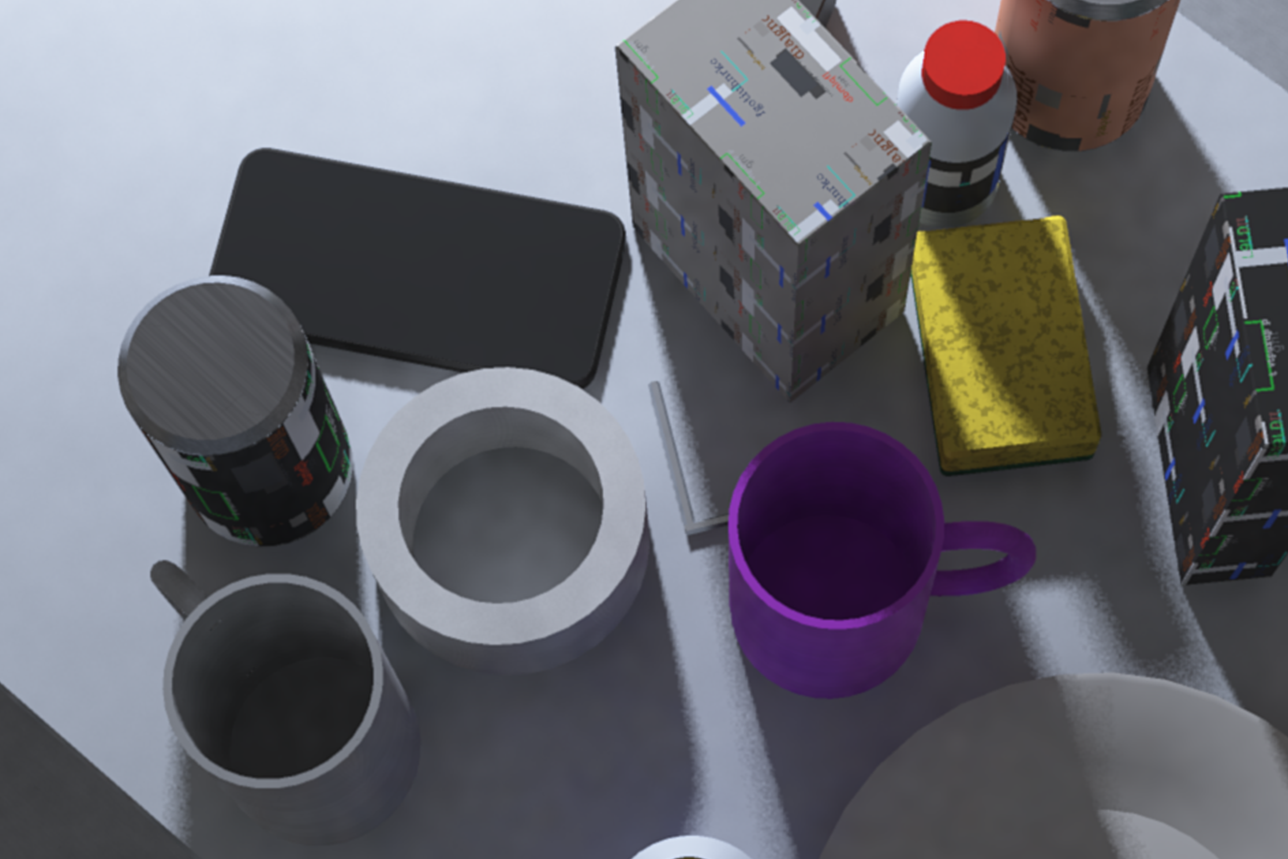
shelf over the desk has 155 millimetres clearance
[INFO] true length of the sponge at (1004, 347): 97 millimetres
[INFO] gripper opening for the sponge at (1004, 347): 63 millimetres
